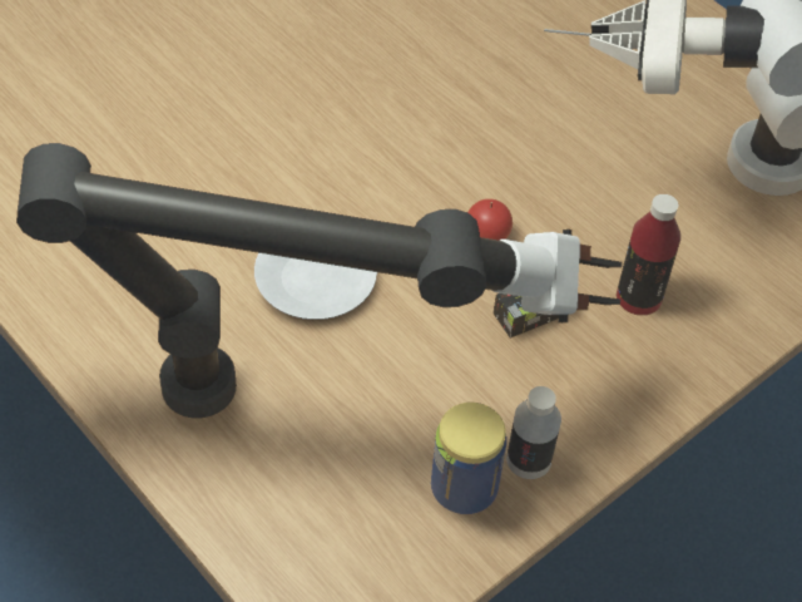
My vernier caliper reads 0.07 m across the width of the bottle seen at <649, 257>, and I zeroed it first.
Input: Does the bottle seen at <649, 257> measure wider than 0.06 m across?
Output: Yes.
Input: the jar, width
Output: 0.09 m.
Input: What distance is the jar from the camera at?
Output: 1.93 m.
